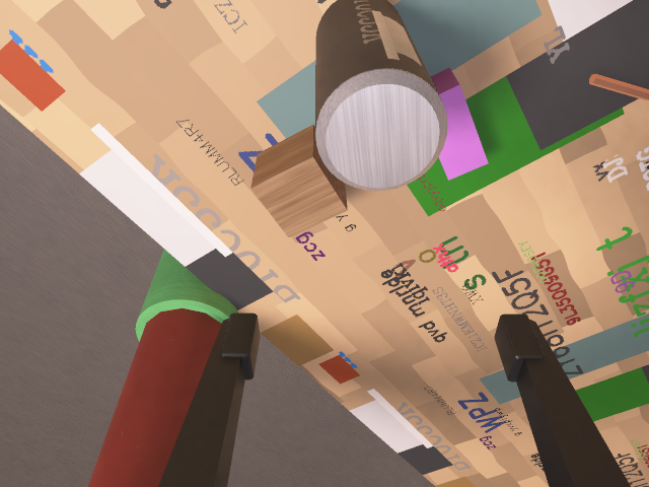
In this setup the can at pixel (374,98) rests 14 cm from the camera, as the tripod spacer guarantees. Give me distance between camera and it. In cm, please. 14 cm.
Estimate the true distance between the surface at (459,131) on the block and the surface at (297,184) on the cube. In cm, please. 7.8 cm.
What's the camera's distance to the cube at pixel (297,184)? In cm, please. 23.3 cm.
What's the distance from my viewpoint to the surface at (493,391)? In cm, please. 38.9 cm.
